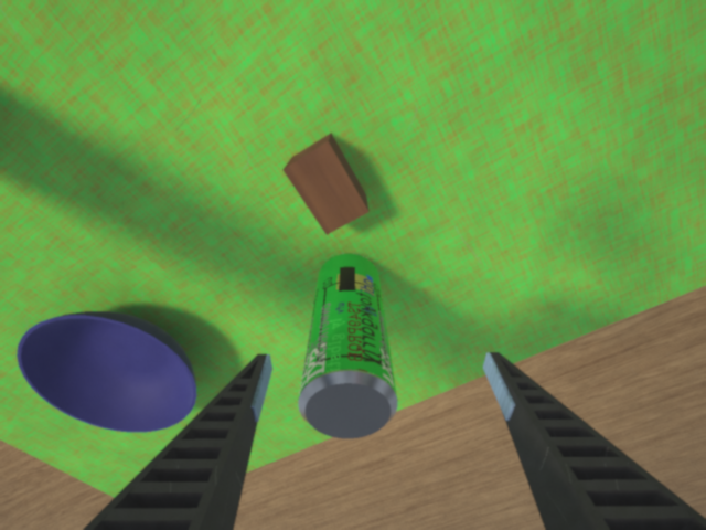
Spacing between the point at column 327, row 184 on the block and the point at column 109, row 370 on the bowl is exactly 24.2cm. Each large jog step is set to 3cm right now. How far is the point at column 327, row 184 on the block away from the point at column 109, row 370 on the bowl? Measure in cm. 24.2
